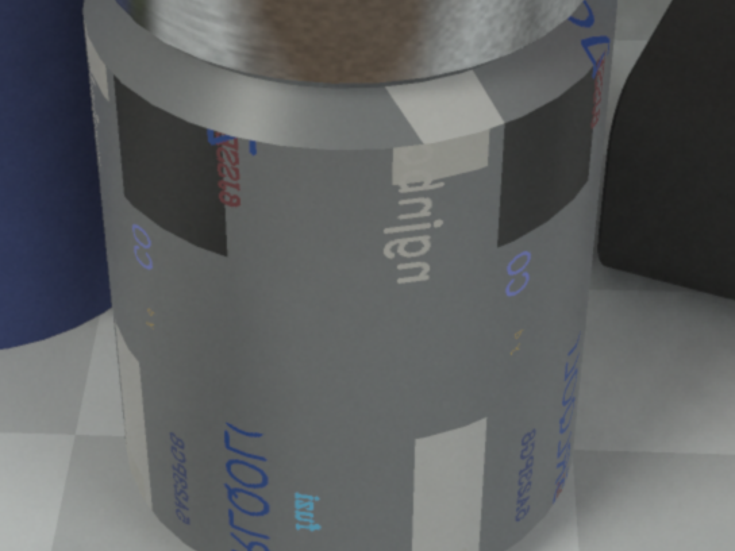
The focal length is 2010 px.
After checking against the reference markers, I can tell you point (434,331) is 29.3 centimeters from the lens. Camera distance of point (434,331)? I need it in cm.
29.3 centimeters
